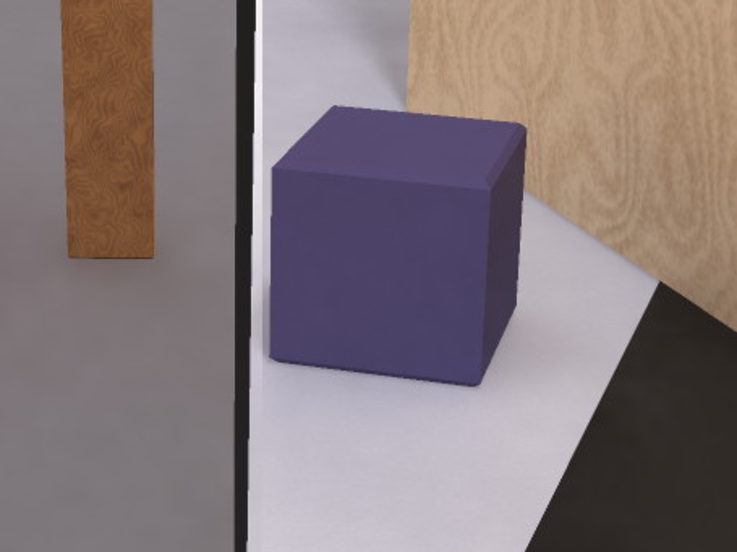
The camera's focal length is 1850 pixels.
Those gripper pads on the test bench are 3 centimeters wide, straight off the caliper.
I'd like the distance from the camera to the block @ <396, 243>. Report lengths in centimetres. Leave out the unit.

29.6

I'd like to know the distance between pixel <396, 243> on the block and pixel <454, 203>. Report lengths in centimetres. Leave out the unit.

1.2

